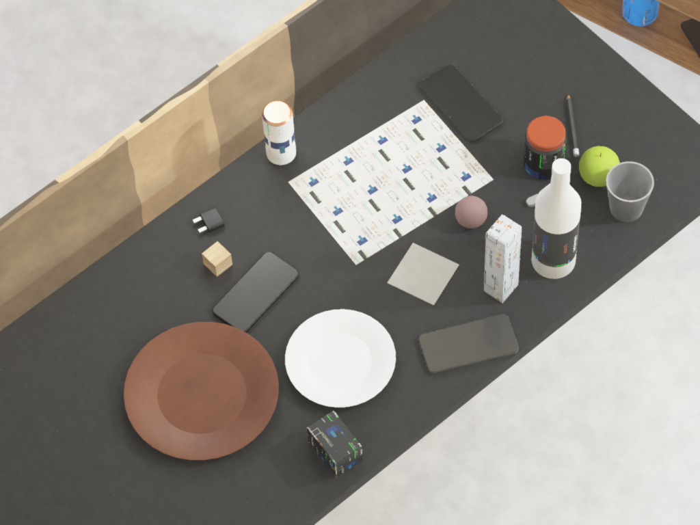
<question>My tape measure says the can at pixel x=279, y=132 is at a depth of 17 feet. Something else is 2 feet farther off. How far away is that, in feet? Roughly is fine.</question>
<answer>19</answer>
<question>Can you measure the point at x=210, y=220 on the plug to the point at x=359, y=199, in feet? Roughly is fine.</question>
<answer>1</answer>
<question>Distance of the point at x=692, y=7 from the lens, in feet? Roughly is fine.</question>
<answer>21</answer>
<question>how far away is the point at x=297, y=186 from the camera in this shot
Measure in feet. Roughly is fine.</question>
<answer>17</answer>
